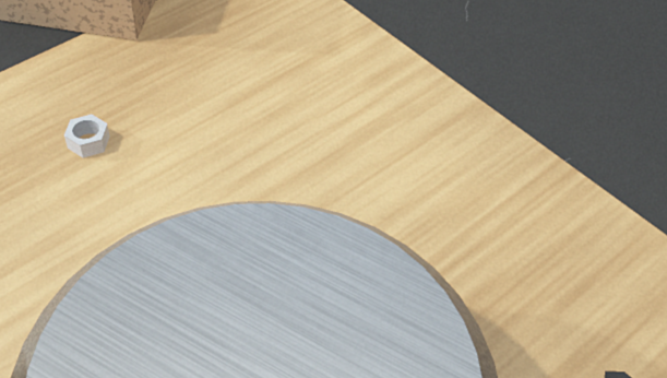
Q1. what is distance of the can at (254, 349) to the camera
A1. 150 mm

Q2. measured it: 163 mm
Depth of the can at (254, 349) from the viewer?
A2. 163 mm

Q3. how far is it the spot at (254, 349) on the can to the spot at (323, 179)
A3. 86 mm

